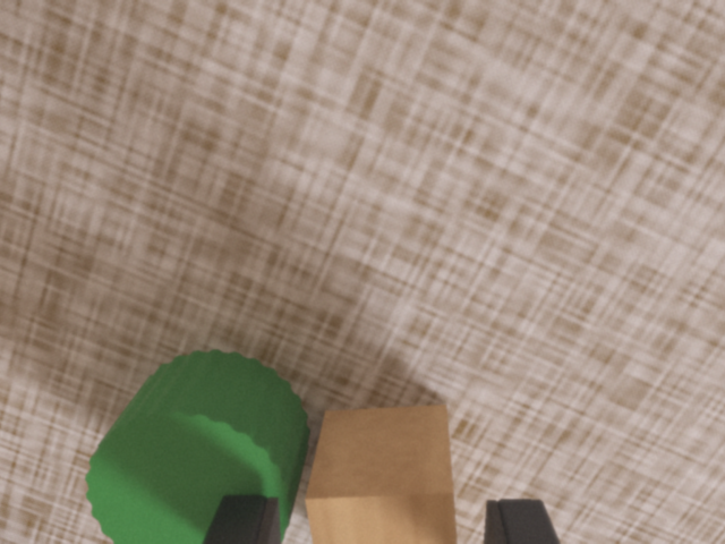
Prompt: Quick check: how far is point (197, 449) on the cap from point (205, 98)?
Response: Looks like 64 millimetres.

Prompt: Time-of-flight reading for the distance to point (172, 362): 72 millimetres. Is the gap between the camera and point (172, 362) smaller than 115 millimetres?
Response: yes

